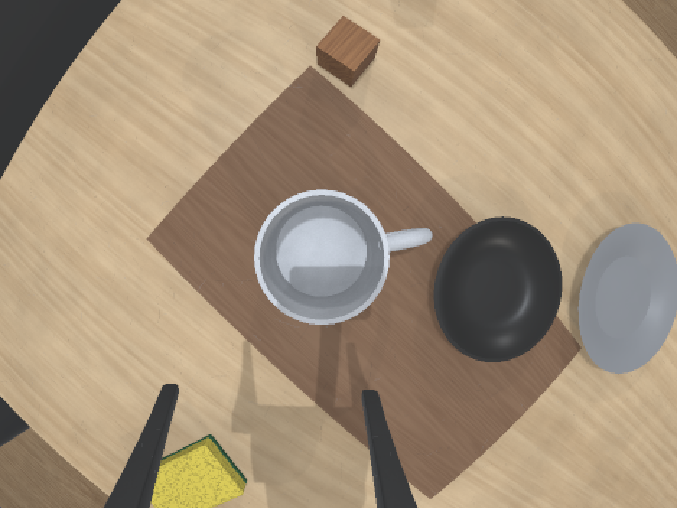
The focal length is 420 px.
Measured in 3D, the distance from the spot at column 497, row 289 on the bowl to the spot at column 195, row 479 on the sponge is 305 millimeters.
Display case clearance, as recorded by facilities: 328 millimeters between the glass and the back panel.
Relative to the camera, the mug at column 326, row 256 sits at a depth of 325 millimeters.
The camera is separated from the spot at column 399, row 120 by 327 millimeters.
